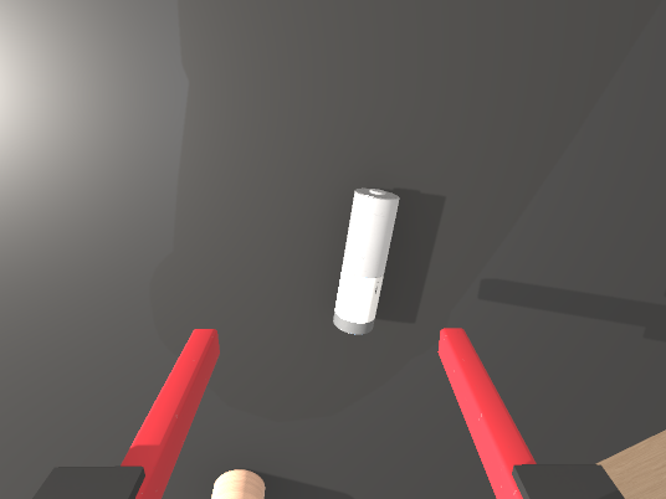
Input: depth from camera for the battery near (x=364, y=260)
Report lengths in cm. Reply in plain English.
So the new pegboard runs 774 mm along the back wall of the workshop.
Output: I'd say 19.4 centimetres.
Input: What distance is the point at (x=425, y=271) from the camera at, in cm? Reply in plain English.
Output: The depth is 22.1 centimetres.
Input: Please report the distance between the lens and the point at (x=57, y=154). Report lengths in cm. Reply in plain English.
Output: The camera is 18.7 centimetres from the point at (x=57, y=154).
